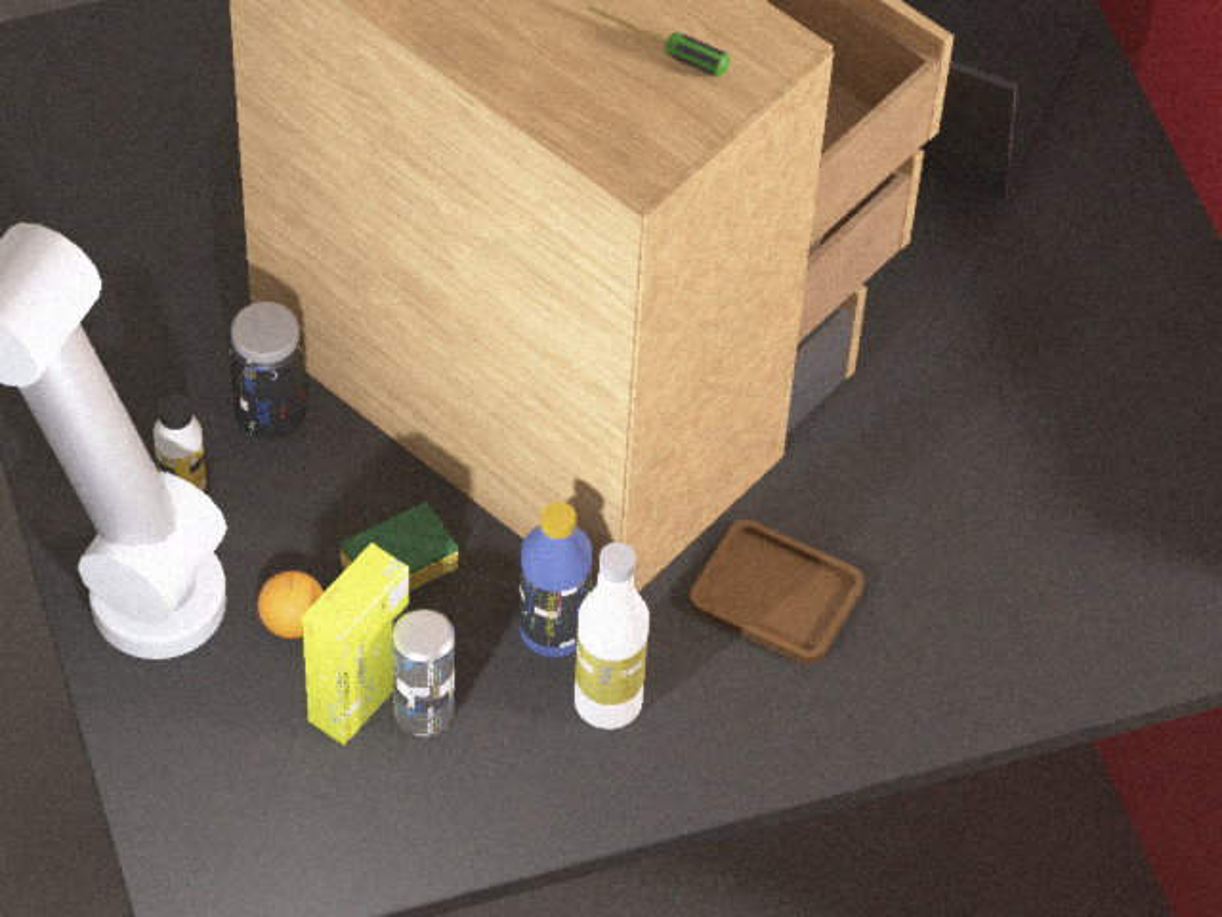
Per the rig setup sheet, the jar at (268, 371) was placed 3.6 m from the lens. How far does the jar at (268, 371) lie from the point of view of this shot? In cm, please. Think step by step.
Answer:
Depth ≈ 360.0 cm (as stated)
So the depth is 360.0 cm.
